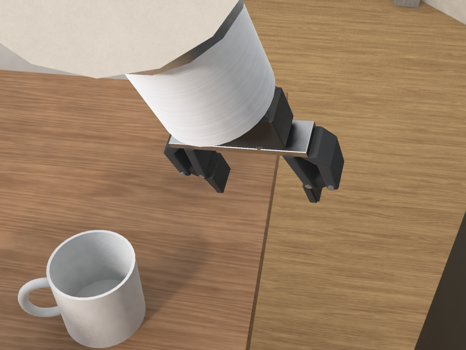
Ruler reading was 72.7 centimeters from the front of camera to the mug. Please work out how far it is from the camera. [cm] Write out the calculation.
Depth = 72.7 cm (given)
Answer: 72.7 cm
